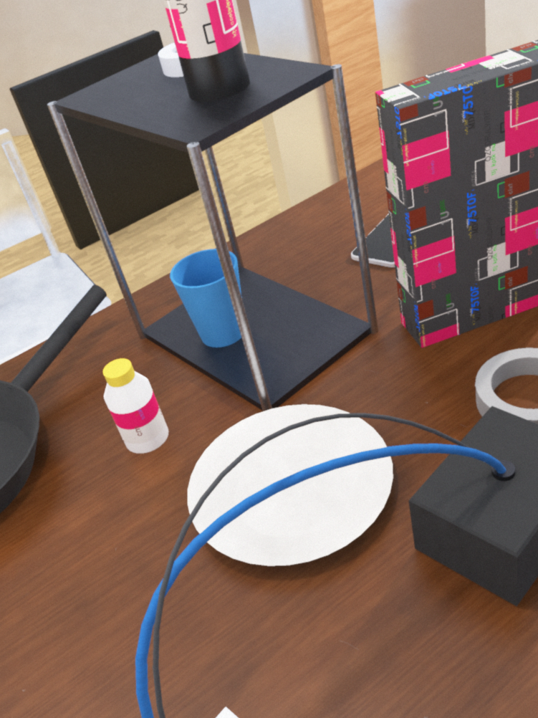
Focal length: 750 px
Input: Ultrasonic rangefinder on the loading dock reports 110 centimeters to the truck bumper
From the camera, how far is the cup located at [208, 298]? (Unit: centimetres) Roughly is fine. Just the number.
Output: 86
